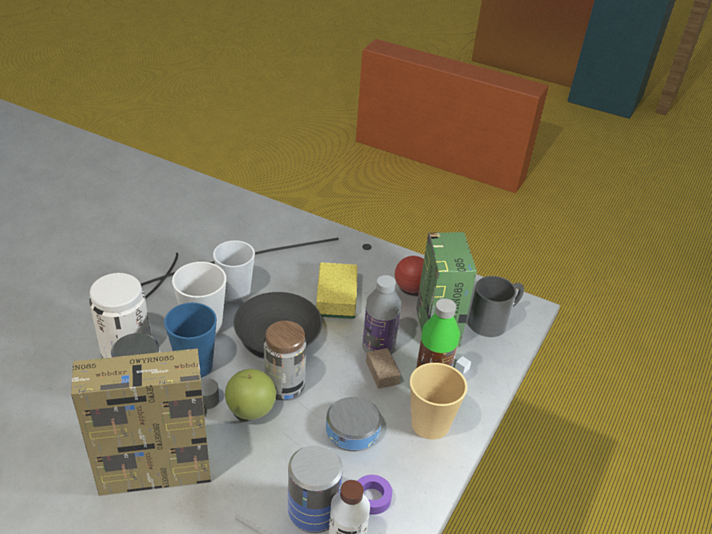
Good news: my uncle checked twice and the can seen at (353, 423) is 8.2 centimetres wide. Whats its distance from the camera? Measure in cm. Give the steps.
Real span = 8.2 cm, as given
Endpoints: (326, 421), (380, 425)
Apparent span = sqrt((380 - 326)^2 + (425 - 421)^2) = 54 px
Focal length: about 810 px
Depth = focal length * real span / apparent span = 810 * 8.2 / 54 = 123.0 cm
